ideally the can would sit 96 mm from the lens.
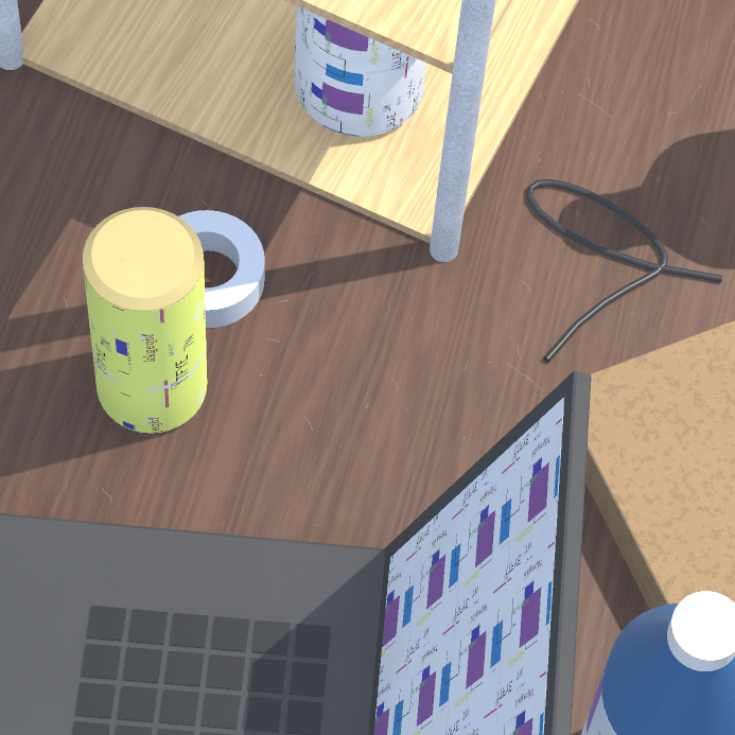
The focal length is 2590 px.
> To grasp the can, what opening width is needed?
Around 52 mm across.
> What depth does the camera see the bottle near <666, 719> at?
Looks like 1077 mm.
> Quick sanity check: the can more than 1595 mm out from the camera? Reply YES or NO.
NO
